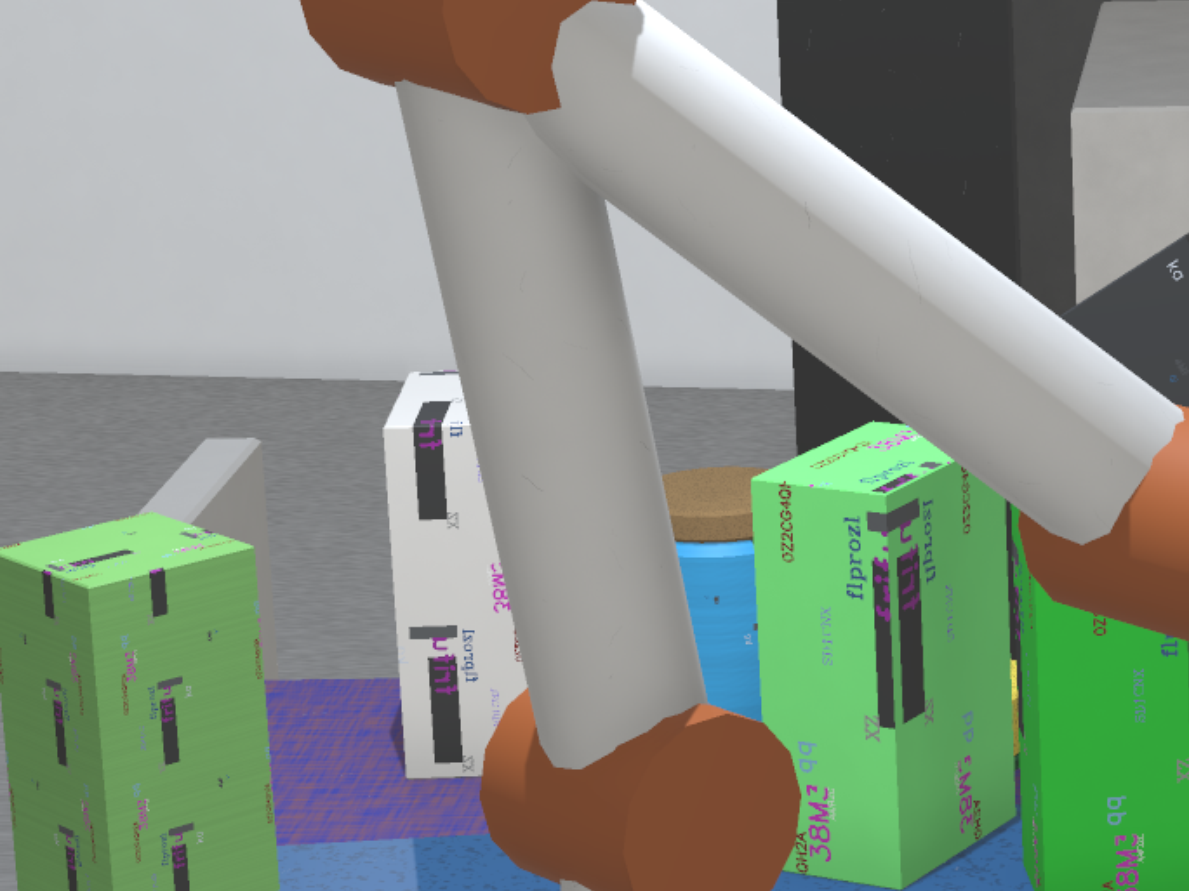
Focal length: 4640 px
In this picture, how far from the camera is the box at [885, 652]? about 189 centimeters
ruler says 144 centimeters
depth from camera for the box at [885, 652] 144 centimeters
